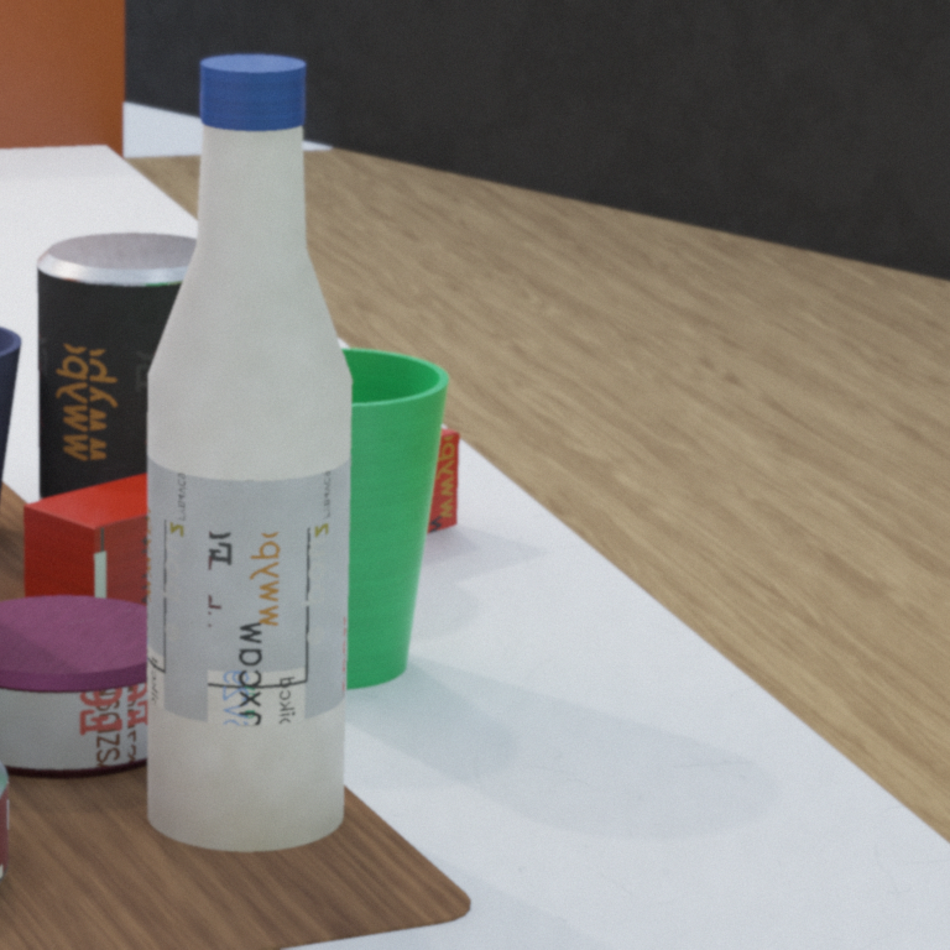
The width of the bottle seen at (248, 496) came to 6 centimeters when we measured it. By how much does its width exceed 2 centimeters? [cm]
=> 4 centimeters.
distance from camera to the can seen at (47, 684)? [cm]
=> 106 centimeters.
